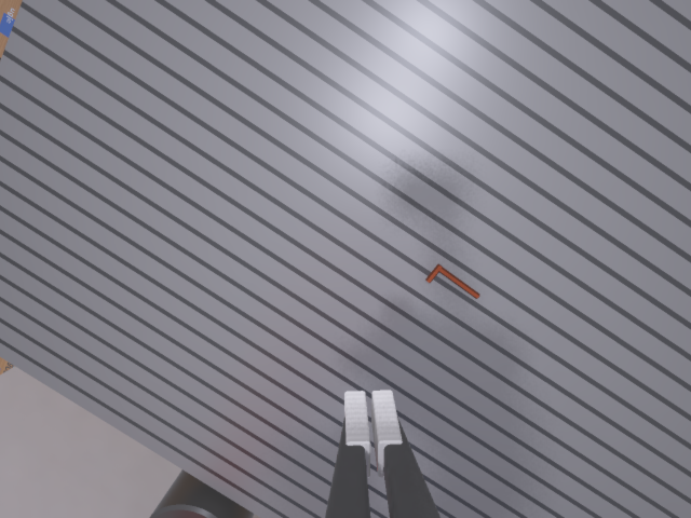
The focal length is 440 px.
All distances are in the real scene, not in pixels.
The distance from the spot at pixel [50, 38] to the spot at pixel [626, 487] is 58 centimeters.
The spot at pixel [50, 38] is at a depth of 33 centimeters.
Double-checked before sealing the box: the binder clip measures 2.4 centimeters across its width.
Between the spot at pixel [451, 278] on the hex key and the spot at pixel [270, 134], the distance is 17 centimeters.
